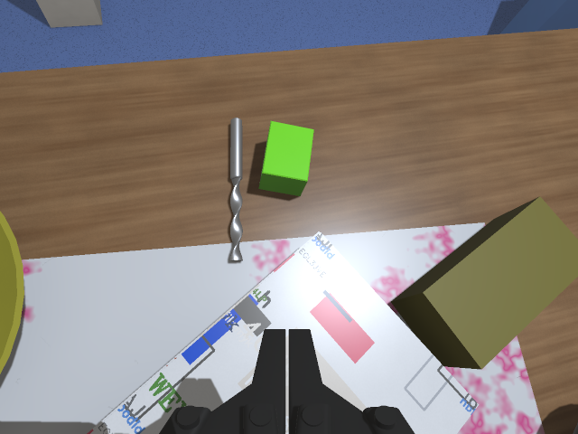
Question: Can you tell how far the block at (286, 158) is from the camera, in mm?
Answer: The camera is separated from the block at (286, 158) by 225 mm.

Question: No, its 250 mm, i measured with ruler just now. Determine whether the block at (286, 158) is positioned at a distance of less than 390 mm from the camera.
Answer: yes

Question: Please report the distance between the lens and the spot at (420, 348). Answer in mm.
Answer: The camera sees the spot at (420, 348) at a depth of 223 mm.

